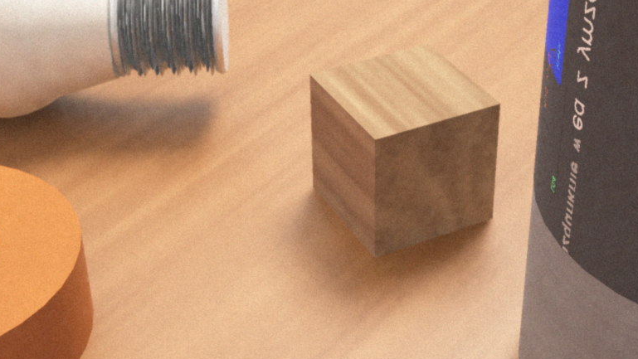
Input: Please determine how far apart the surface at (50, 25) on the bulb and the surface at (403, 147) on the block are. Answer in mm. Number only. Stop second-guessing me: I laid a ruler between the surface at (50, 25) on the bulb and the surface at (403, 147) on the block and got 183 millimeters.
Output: 183
